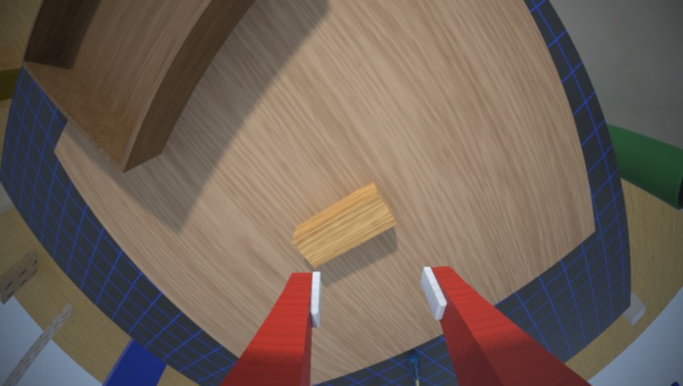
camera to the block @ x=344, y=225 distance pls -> about 20 centimeters
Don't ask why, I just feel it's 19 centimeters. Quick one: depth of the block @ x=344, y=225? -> about 20 centimeters
